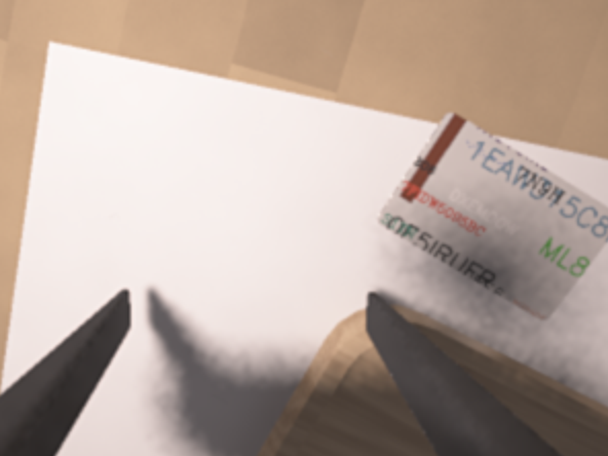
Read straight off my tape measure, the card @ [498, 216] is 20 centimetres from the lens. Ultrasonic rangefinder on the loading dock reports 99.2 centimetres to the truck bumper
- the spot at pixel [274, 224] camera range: 18.4 centimetres
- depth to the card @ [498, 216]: 20 centimetres
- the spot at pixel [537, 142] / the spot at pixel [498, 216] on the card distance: 4 centimetres
